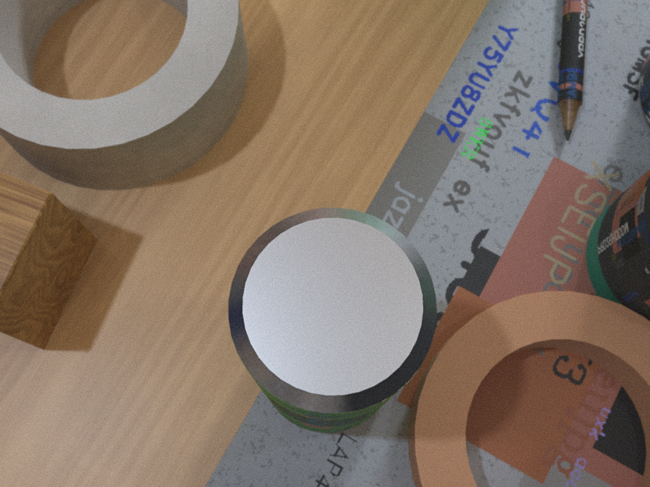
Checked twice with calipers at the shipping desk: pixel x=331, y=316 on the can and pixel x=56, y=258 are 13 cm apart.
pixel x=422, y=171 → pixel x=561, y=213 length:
5.4 cm
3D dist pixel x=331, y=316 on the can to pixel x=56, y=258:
13 cm
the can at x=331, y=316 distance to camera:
17.8 cm
